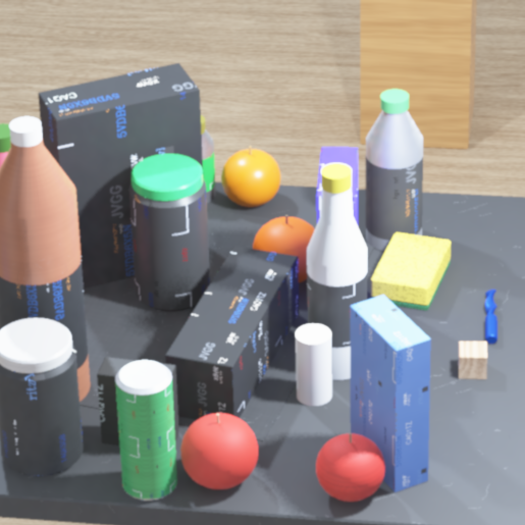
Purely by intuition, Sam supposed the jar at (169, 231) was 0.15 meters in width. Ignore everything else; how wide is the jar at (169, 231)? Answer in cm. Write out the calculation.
Distance ~ 272.6 cm
Edges: (132, 234), (207, 231)
Apparent size = sqrt((207 - 132)**2 + (234 - 231)**2) = 75 px
Focal length ~ 2590 px
Real size = distance * apparent size / focal length = 272.6 * 75 / 2590 = 7.9 cm
